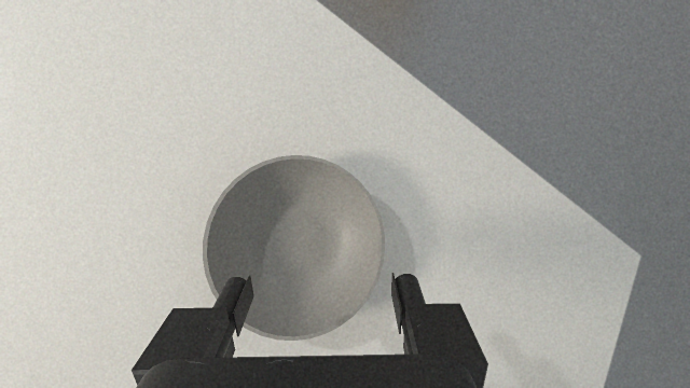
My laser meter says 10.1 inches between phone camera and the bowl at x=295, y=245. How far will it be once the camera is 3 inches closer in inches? 7.1
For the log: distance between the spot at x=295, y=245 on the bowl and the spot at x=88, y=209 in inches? 5.6
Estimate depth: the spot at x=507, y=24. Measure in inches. 49.2
